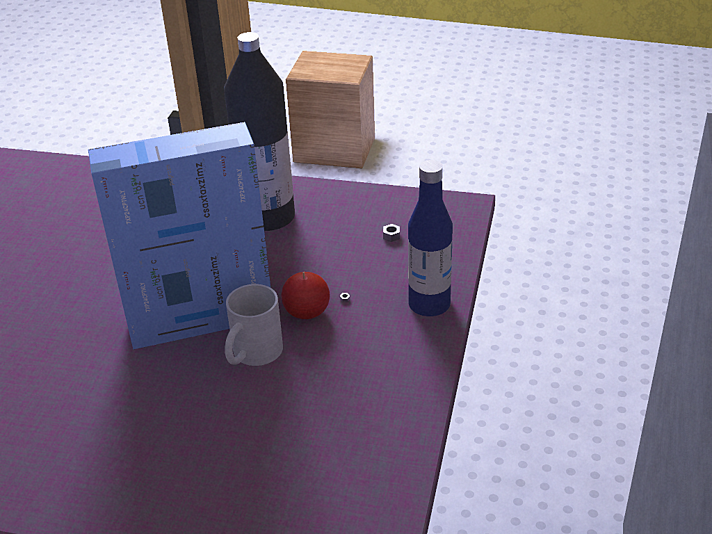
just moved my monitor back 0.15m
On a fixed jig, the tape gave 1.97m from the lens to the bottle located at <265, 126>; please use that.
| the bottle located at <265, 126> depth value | 1.97m |
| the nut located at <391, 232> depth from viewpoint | 2.07m |
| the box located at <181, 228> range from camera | 1.72m |
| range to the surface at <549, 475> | 2.93m |
